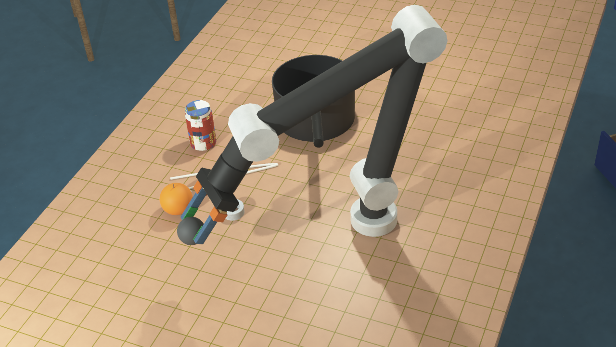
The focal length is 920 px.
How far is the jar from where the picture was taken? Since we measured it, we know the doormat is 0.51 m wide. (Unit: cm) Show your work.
Physical size ≈ 12.1 cm
Edge pixels: (196, 100), (204, 150)
Size in pixels = √((204 − 196)² + (150 − 100)²) = 51 px
Depth = focal length × physical size ÷ size in pixels = 920 × 12.1 ÷ 51 = 218.3 cm
